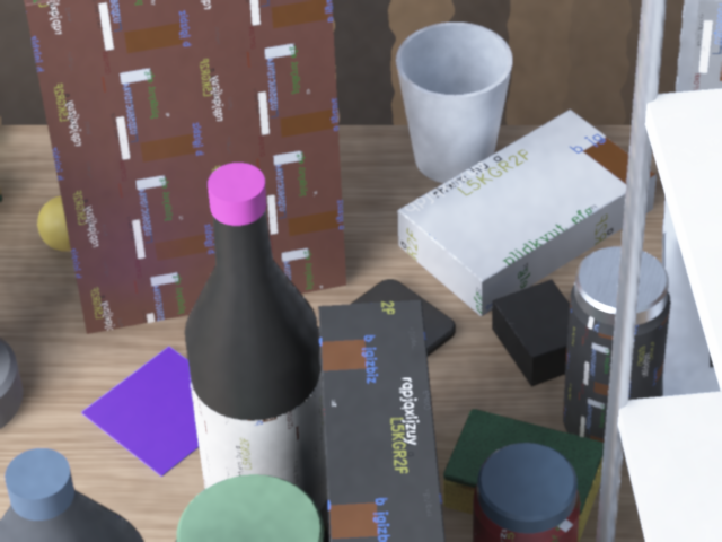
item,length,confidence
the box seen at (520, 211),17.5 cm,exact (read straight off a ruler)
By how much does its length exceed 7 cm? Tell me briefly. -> It works out to 10.5 cm.
